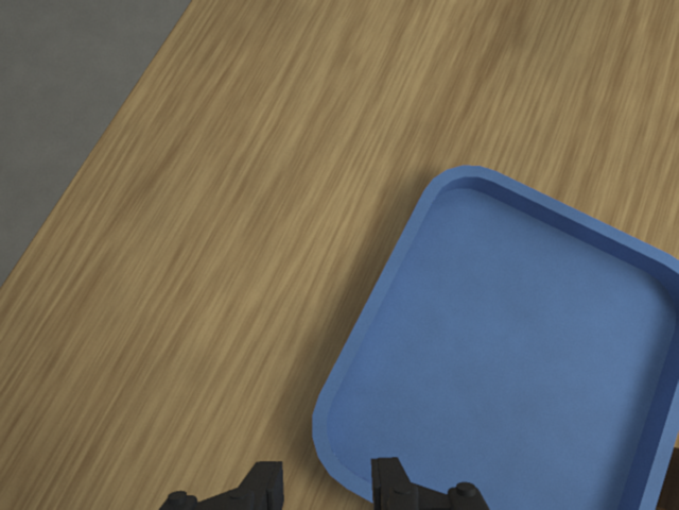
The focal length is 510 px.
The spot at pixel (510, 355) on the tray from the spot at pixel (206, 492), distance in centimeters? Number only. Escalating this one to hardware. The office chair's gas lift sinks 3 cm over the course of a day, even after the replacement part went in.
16.7
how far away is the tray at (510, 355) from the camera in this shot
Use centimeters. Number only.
26.8
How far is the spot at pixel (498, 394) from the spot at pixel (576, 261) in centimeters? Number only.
8.7
